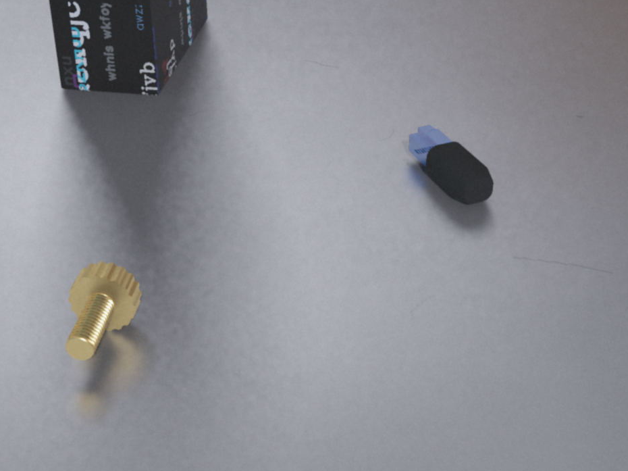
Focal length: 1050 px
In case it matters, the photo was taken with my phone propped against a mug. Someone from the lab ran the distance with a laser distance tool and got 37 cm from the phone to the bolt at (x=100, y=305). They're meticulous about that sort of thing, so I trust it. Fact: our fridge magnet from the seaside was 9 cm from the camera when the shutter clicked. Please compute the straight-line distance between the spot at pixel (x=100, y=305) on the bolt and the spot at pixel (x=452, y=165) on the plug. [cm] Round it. 17 cm
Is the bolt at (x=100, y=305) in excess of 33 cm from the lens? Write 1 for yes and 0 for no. 1
